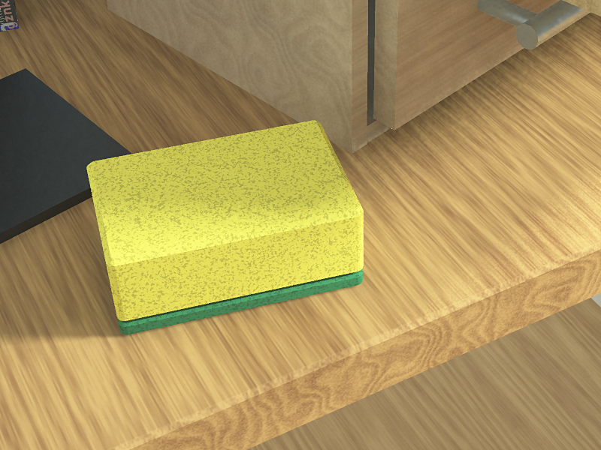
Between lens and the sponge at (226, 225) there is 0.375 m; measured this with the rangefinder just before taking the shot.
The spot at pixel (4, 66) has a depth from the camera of 0.521 m.
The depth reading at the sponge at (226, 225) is 0.375 m.
